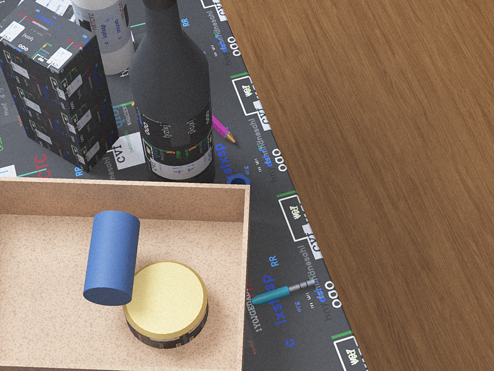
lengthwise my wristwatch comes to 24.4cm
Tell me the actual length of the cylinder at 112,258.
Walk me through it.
Depth ≈ 88.8 cm
Edges: (105, 305), (119, 211)
Span in the image = √((119 - 105)² + (305 - 211)²) = 95 px
Focal length ≈ 900 px
Actual span = depth · span in the image / focal length = 88.8 · 95 / 900 = 9.4 cm
